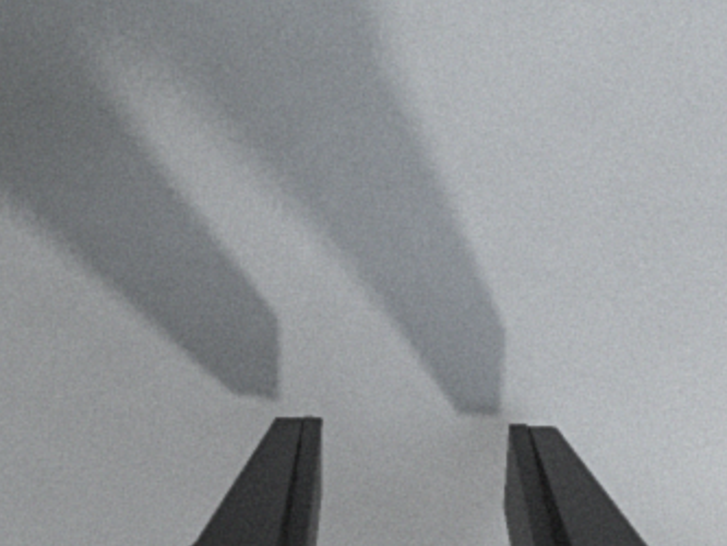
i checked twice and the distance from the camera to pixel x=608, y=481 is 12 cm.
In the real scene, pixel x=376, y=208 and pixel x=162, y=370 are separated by 3 cm, point to point.
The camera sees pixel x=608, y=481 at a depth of 12 cm.
